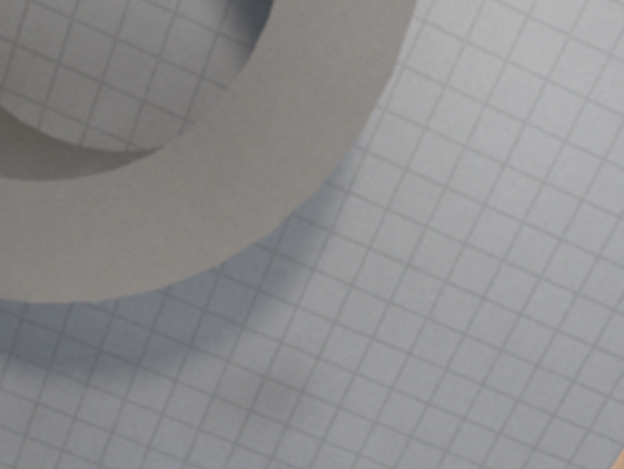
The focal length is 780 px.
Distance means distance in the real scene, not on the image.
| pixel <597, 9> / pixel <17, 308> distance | 5.4 inches |
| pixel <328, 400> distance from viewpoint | 7 inches |
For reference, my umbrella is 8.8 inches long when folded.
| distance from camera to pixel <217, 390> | 7 inches |
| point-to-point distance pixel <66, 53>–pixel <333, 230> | 2.6 inches |
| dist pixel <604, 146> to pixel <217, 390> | 3.9 inches |
